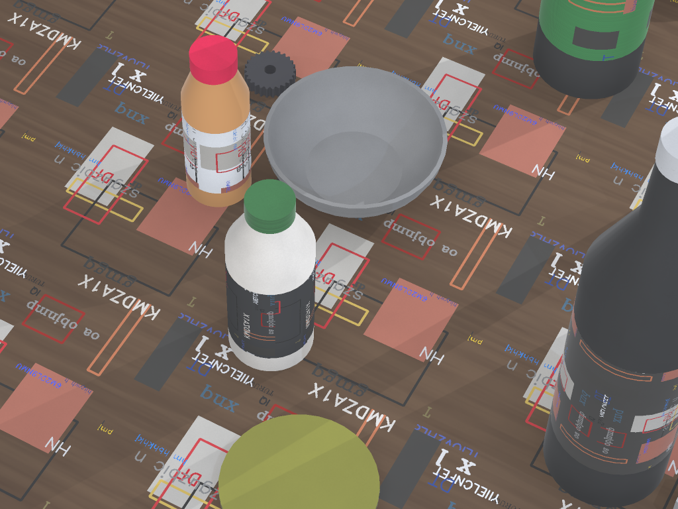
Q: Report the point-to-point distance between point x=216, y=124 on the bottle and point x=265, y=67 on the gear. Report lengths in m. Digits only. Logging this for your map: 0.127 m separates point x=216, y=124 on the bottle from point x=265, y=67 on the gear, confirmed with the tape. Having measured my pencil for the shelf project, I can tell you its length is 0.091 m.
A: 0.127
